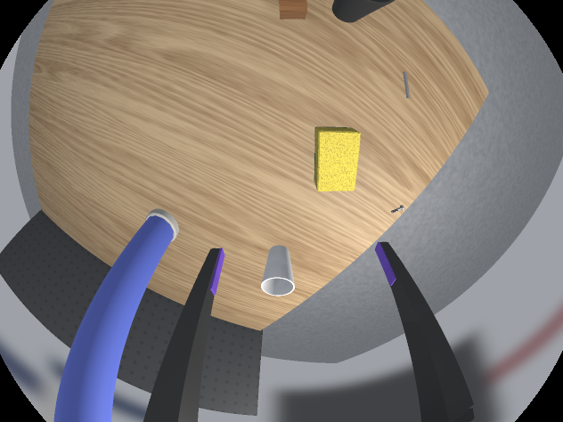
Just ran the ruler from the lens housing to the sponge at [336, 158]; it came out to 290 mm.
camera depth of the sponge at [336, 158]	290 mm.
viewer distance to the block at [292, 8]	164 mm.
